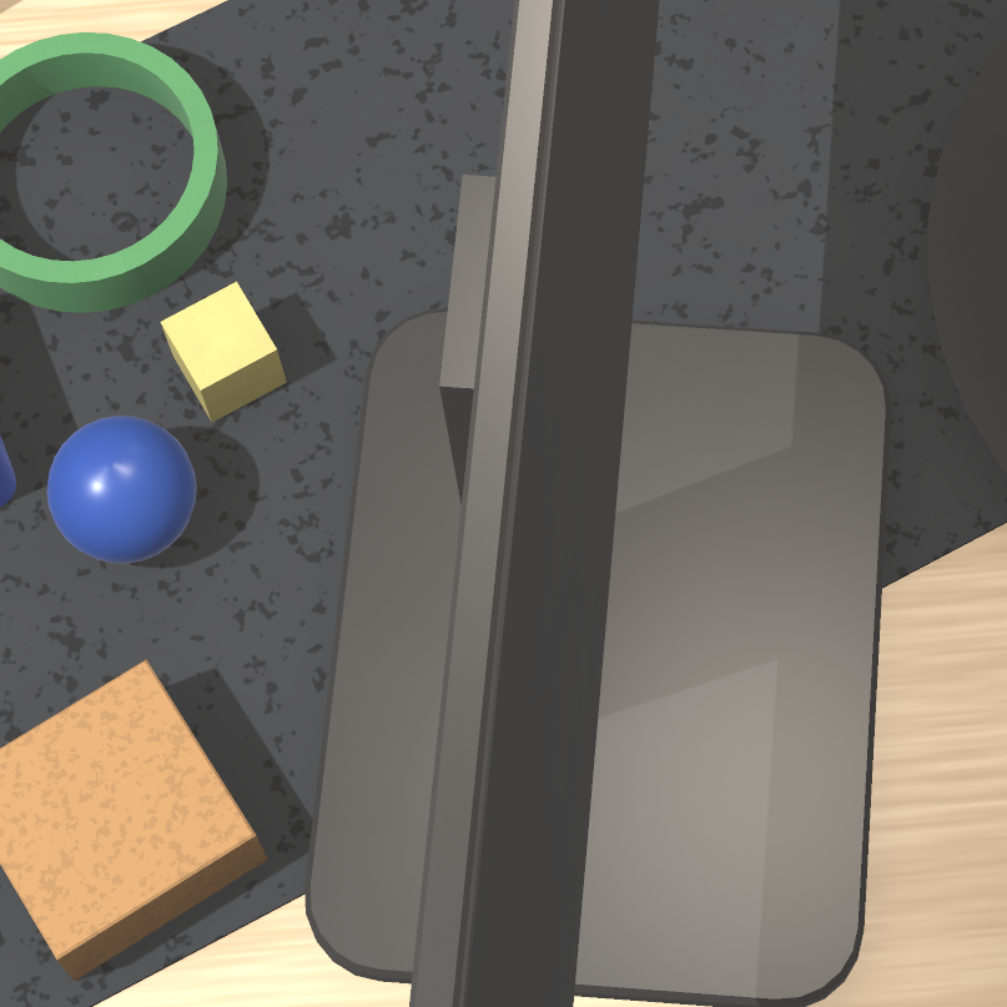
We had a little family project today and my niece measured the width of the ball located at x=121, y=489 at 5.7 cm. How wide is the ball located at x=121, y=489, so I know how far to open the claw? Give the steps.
Physical span ~ 5.7 cm (your figure)
No estimate is needed, so the answer is 5.7 cm.
